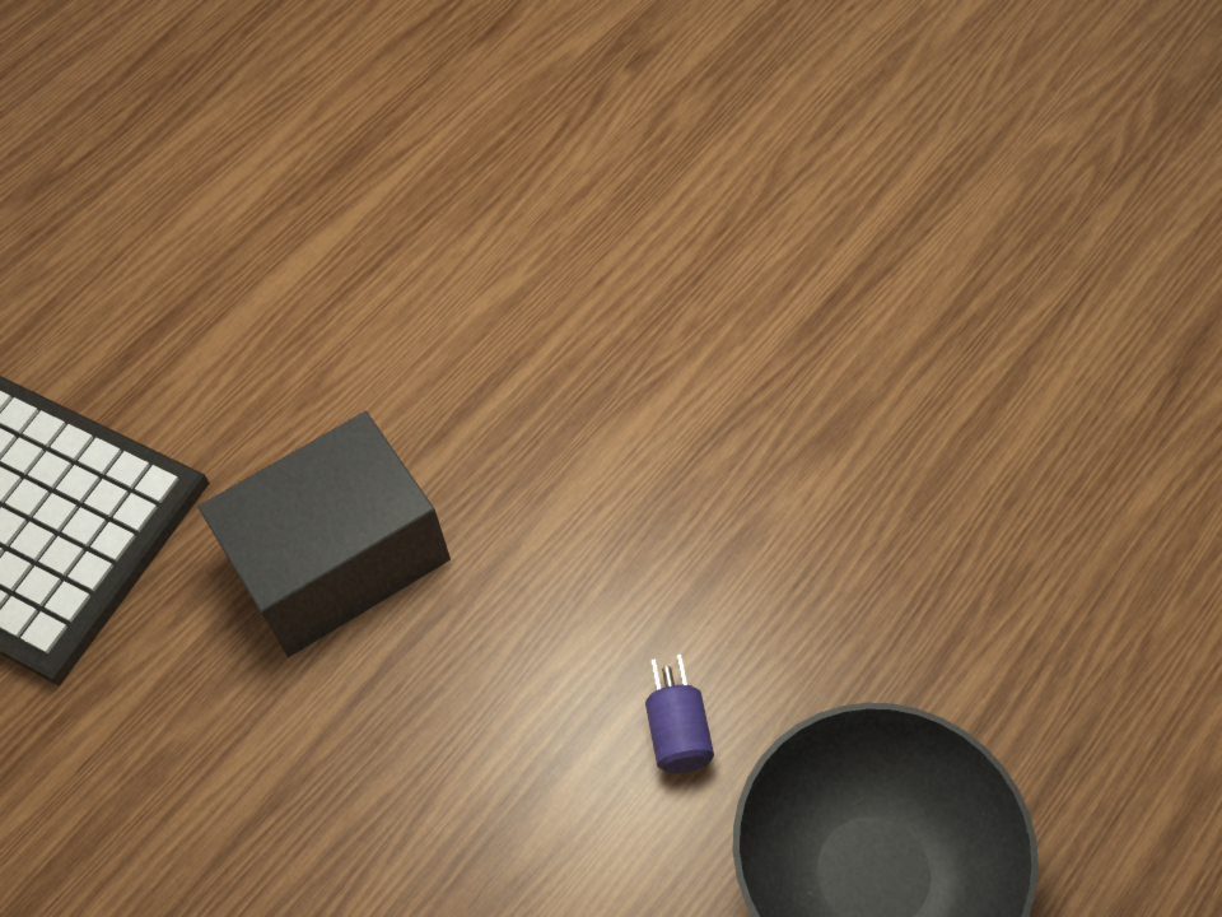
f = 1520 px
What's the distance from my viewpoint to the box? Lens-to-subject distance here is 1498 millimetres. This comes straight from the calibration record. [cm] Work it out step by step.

Distance = 149.8 cm (given)
No estimate is needed, so the answer is 149.8 cm.
